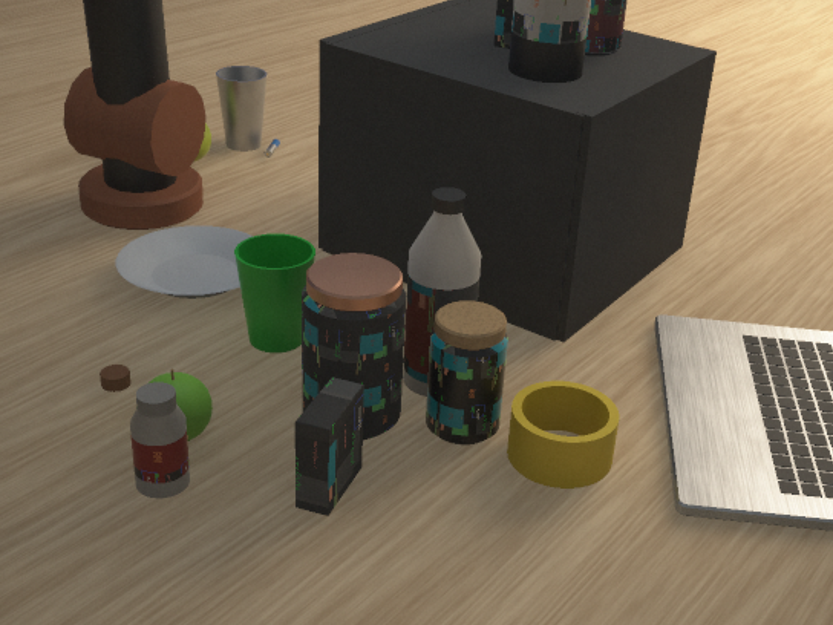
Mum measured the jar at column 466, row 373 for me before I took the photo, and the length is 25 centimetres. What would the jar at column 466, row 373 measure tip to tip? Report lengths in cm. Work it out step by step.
True size ≈ 25.0 cm (from the question)
Answer: 25.0 cm
